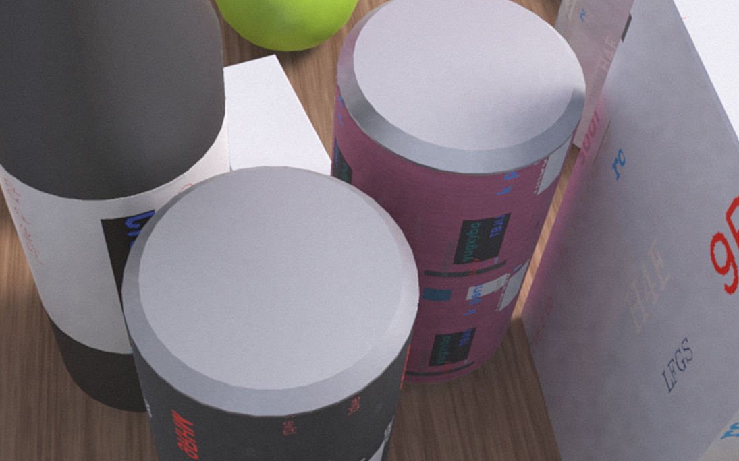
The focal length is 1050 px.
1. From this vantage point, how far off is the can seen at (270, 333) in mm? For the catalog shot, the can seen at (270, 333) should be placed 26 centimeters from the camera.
approximately 224mm
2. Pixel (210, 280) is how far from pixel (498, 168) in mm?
approximately 77mm
